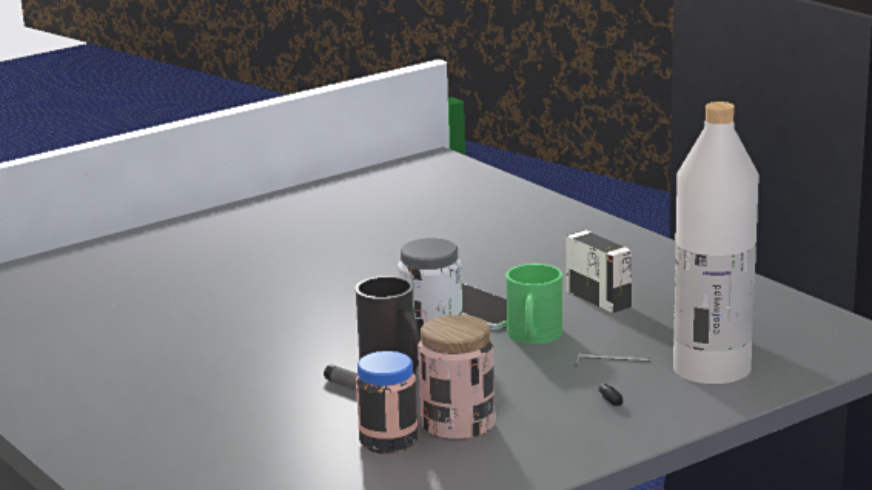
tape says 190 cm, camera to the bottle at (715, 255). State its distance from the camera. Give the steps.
Depth ≈ 190.0 cm (as stated)
There's nothing to calculate: the depth is 190.0 cm.
